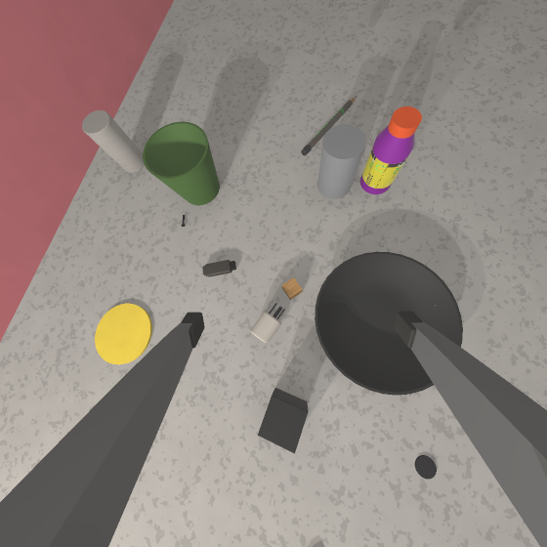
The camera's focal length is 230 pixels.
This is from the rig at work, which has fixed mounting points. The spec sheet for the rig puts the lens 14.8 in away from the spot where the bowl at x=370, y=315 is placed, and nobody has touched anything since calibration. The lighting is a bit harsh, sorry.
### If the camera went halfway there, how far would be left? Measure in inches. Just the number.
7.4

